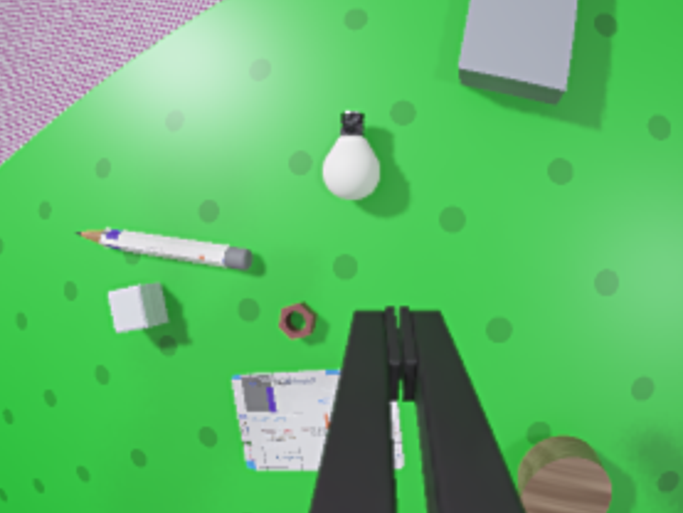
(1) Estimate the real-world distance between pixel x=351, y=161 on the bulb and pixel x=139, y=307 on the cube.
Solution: 13.1 cm
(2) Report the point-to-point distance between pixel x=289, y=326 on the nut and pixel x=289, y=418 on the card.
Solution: 4.9 cm
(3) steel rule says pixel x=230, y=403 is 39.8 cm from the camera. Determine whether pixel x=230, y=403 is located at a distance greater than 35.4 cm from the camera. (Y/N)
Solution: Y
